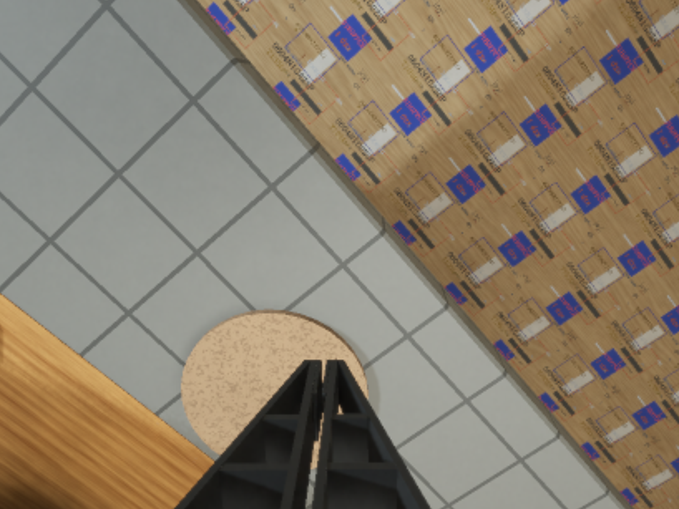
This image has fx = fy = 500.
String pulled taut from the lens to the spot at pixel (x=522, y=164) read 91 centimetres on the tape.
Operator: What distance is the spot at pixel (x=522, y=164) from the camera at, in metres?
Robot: 0.91 metres
